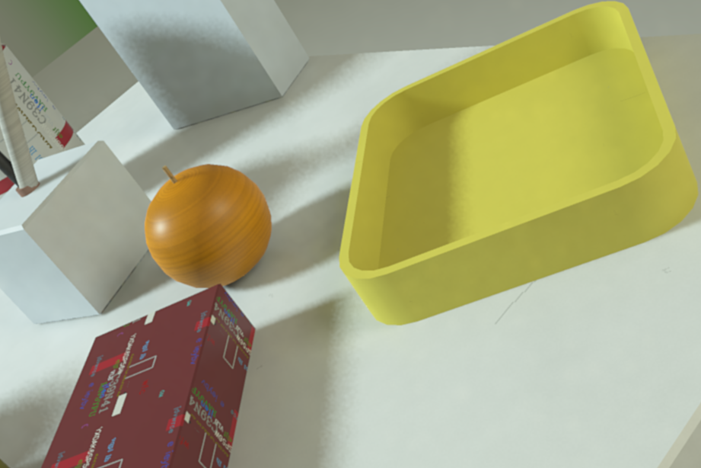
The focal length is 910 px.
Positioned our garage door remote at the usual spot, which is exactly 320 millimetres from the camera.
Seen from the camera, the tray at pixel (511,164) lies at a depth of 435 millimetres.
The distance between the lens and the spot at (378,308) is 386 millimetres.
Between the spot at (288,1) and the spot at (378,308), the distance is 3194 millimetres.
